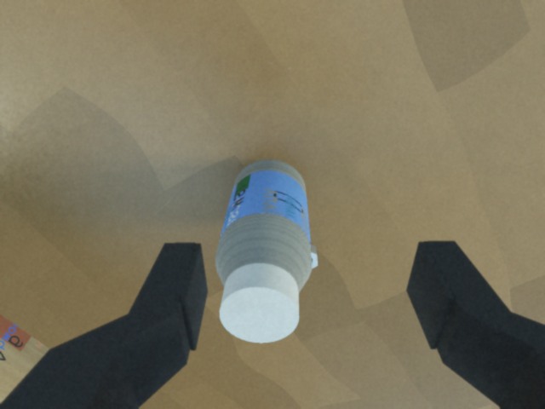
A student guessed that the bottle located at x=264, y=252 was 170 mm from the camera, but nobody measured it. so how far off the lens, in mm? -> 144 mm.
